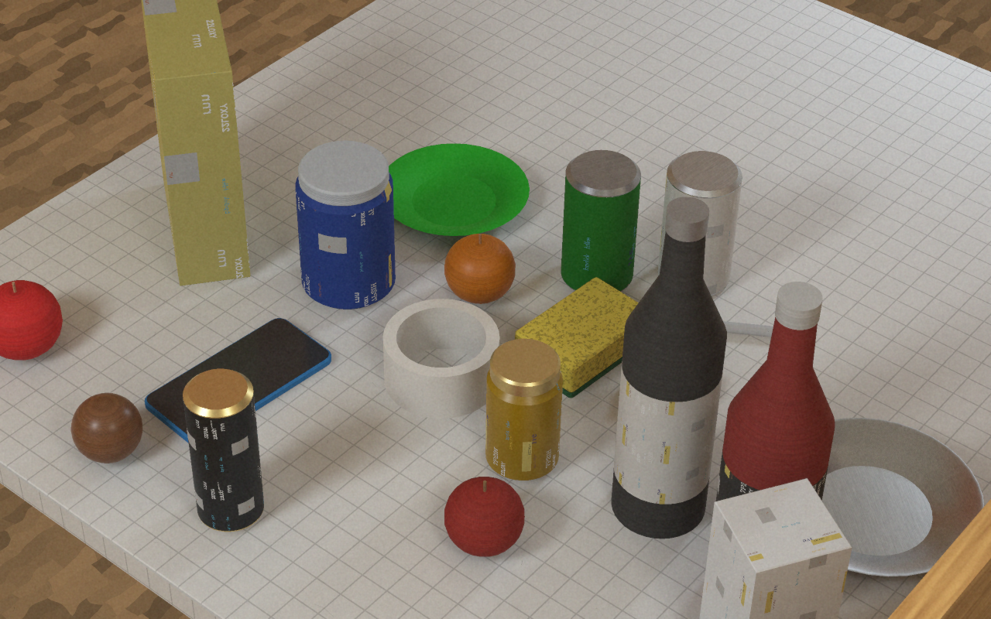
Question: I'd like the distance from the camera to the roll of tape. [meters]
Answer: The roll of tape sits about 1.69 meters away.

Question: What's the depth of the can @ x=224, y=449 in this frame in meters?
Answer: About 1.47 meters.

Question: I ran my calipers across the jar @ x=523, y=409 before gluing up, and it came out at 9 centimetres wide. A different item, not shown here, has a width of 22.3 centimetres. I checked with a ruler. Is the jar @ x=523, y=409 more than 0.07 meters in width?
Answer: Yep.

